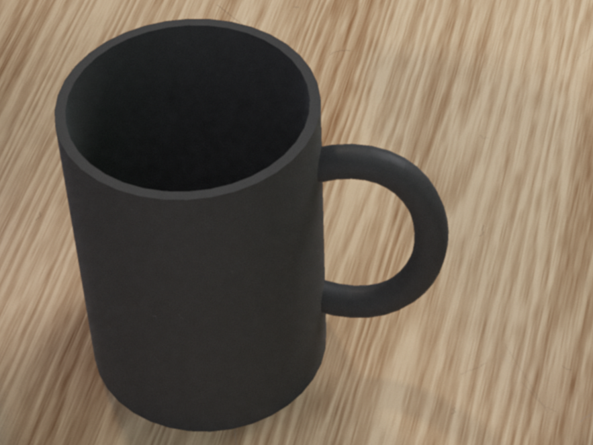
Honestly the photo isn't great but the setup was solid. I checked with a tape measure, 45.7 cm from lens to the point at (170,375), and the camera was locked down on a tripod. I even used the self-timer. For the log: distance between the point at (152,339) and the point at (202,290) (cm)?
2.5 cm
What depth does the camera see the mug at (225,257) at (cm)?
It's 42.6 cm away.
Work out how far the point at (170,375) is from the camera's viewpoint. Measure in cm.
45.7 cm, as you mentioned.
